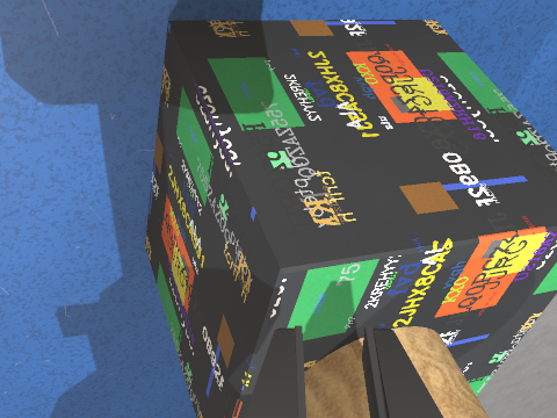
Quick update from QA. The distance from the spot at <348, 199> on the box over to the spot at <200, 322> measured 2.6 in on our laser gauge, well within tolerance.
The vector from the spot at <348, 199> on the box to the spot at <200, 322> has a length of 2.6 in.
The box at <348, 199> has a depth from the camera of 6 in.
